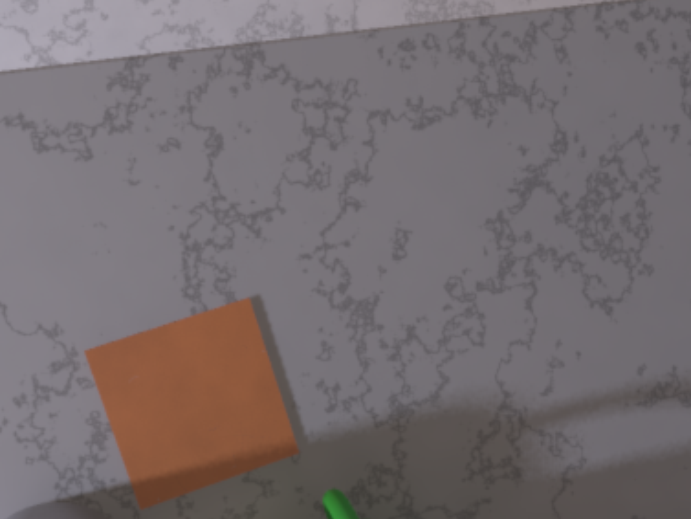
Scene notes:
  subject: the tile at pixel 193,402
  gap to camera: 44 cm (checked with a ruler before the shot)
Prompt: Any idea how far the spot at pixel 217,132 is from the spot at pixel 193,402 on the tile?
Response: About 15 cm

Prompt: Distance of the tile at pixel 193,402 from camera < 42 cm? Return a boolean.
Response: False

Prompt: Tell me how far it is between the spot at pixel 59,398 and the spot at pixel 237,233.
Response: About 13.3 cm

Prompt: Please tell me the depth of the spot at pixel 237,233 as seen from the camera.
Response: About 44.8 cm

